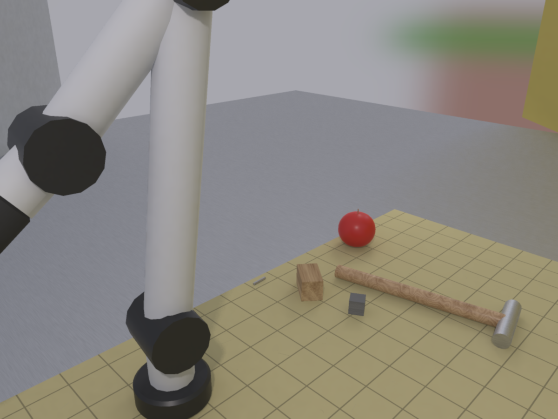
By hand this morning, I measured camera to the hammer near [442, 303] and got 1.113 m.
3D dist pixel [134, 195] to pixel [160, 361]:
3.728 m
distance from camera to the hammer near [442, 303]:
1.113 m
